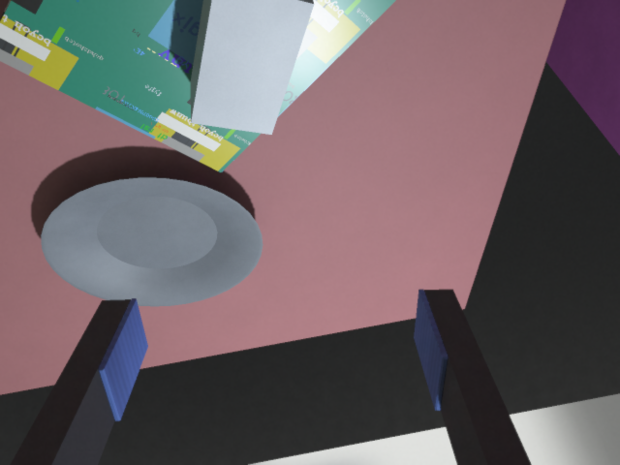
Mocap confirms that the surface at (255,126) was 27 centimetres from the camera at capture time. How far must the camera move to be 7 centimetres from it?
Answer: 20 centimetres
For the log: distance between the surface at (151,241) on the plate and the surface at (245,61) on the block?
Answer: 22.3 centimetres
